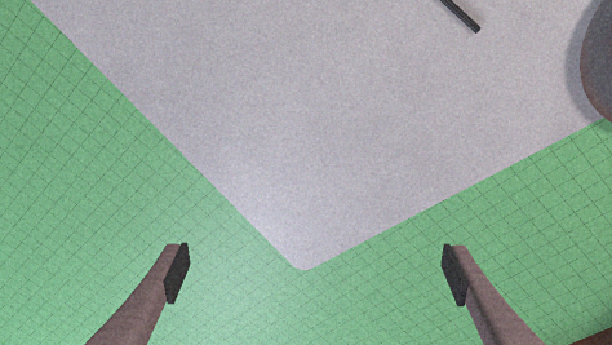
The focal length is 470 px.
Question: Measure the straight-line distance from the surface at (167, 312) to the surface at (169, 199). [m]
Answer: 0.181

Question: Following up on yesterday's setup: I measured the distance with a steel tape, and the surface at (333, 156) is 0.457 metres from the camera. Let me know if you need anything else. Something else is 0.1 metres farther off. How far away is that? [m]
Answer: 0.557

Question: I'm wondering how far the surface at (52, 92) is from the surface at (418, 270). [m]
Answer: 0.42

